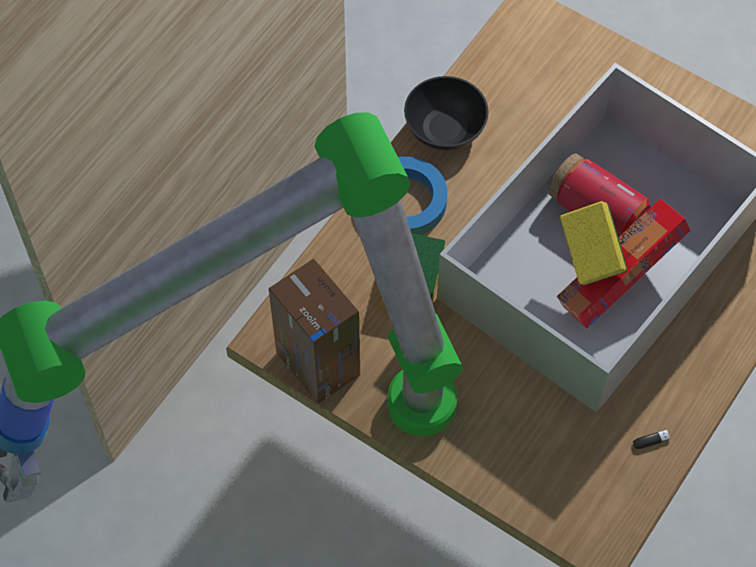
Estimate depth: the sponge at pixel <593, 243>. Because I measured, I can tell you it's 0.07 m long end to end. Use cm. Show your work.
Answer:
Real span ≈ 7.0 cm (given)
Edge pixels: (583, 208), (604, 279)
Apparent span = √((604 - 583)² + (279 - 208)²) = 74 px
Focal length ≈ 1640 px
Distance = focal length · real span / apparent span = 1640 · 7.0 / 74 = 155.1 cm
